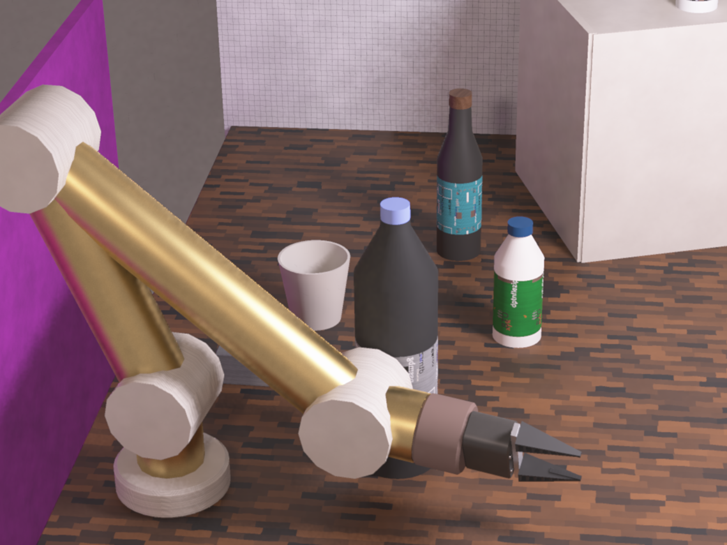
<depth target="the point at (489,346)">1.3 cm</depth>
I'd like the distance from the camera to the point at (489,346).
It looks closer to 204 cm, so I'd double-check that 1.3 cm.
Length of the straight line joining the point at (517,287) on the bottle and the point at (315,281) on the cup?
around 25 cm
